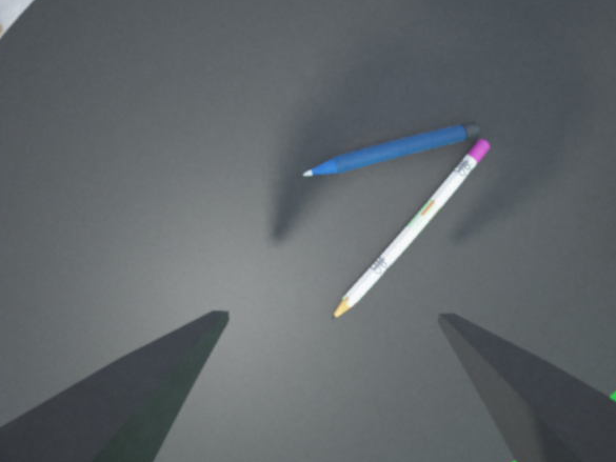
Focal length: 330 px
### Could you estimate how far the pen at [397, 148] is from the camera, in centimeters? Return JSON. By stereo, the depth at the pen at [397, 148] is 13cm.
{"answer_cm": 13}

